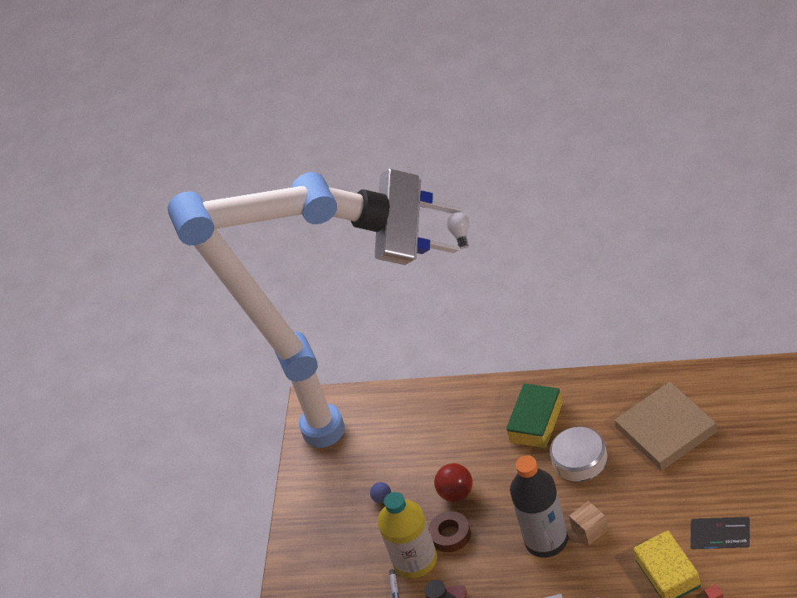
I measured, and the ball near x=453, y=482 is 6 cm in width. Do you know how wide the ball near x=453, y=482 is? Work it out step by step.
True size ≈ 6.0 cm (from the question)
So the width is 6.0 cm.
